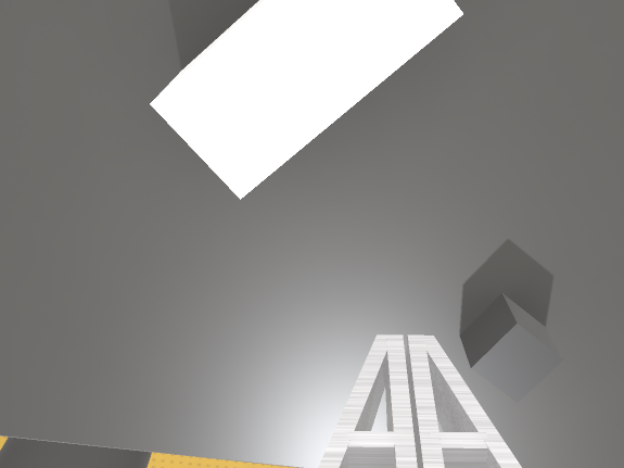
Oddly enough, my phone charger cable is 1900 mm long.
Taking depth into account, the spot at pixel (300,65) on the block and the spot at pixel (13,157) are 117 mm apart.
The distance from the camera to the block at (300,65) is 196 mm.
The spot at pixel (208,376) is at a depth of 290 mm.
